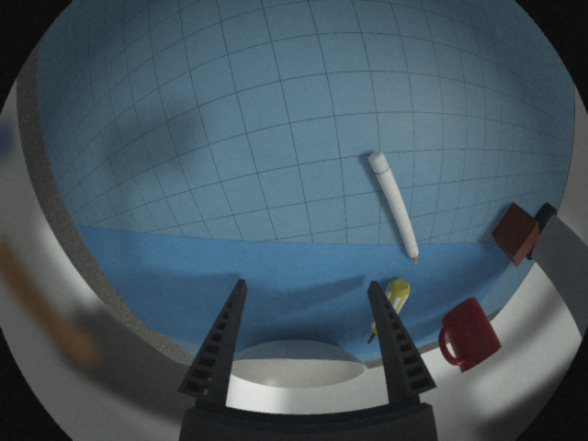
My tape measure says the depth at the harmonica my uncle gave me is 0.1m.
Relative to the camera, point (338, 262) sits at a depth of 0.14m.
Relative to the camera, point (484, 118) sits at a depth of 0.07m.
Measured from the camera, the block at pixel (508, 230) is 0.1m away.
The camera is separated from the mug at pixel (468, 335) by 0.15m.
